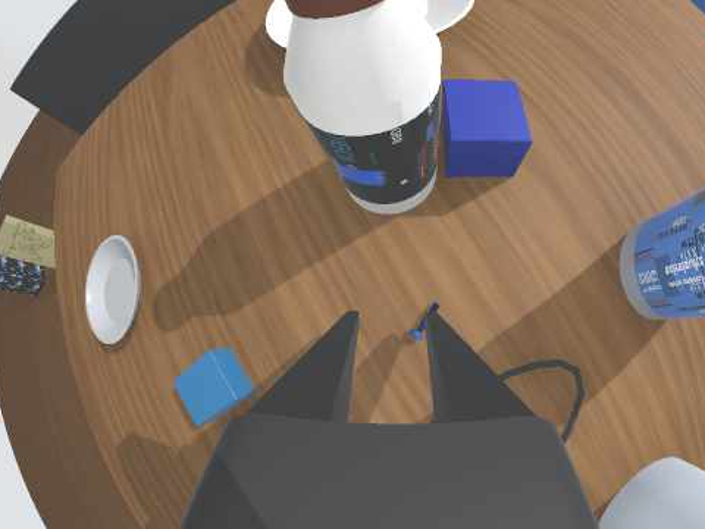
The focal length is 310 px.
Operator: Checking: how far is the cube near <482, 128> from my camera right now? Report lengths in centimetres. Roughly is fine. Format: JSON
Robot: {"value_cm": 12}
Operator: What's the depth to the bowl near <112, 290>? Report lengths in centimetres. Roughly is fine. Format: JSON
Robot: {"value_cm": 20}
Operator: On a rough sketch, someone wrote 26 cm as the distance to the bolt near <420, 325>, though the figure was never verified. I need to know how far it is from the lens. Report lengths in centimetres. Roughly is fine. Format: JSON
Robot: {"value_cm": 15}
